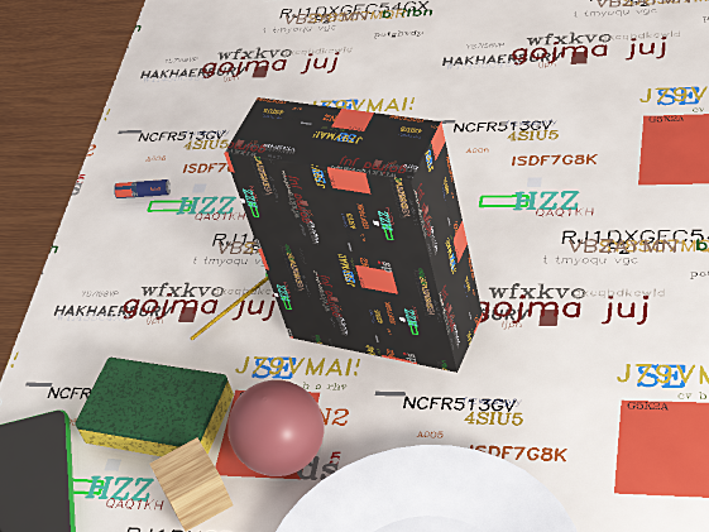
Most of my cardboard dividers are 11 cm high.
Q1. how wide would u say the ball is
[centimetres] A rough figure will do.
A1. 7

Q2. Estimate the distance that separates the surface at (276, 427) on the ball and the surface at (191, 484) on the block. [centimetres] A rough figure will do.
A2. 8

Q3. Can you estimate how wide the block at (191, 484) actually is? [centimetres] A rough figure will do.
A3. 4

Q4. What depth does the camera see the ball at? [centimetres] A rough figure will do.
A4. 115

